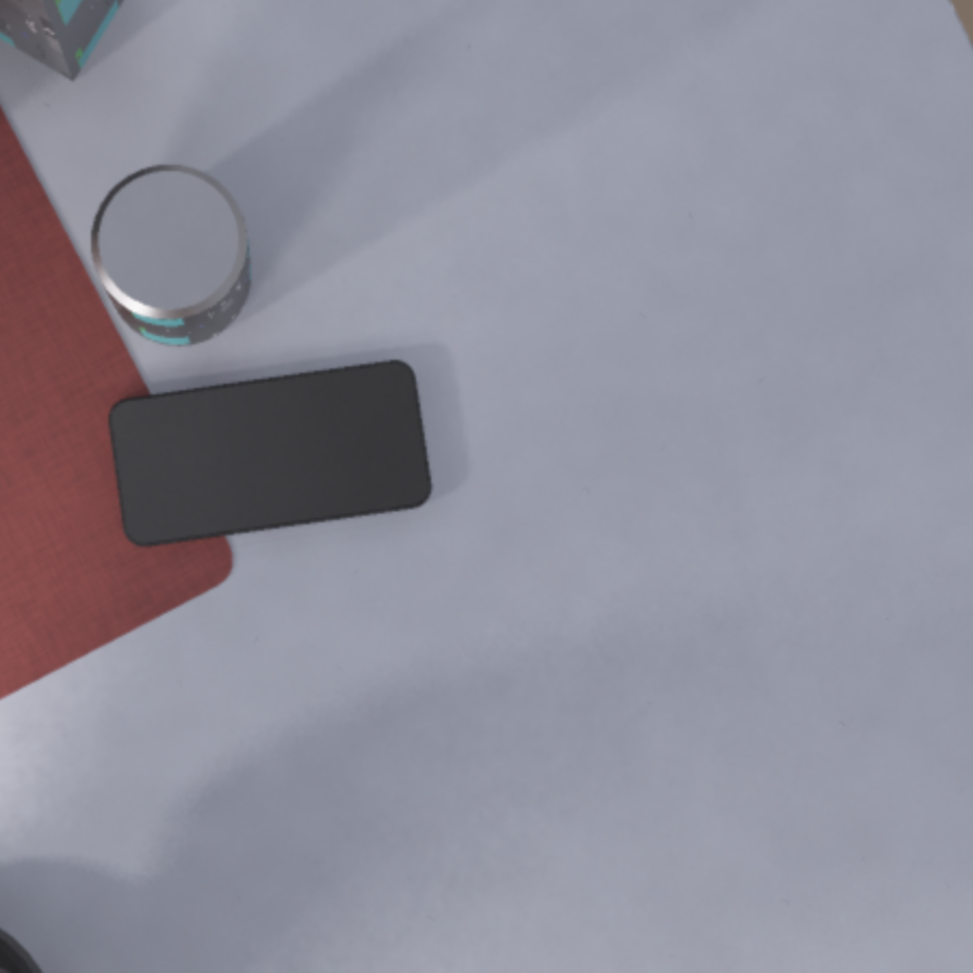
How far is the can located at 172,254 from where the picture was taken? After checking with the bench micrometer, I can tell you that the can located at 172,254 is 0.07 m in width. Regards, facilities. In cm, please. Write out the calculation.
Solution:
Physical size = 7.0 cm, as given
Edges: (107, 287), (243, 220)
Apparent size = √((243 − 107)² + (287 − 220)²) = 152 px
Focal length ≈ 2640 px
Distance = focal length × physical size / apparent size = 2640 × 7.0 / 152 = 121.6 cm
